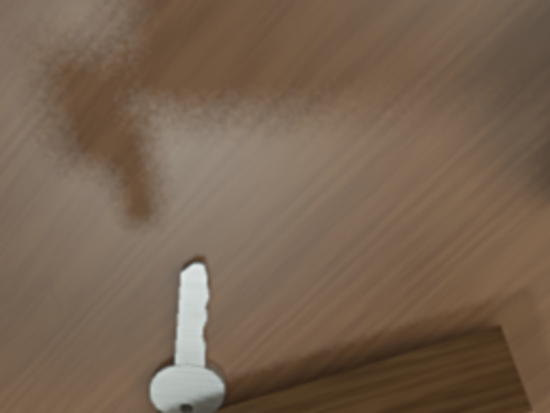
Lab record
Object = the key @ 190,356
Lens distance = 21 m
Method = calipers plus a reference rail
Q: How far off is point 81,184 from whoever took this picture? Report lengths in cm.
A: 18.5 centimeters.
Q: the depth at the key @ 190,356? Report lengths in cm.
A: 21 m can't be right. It looks like about 21 centimeters.
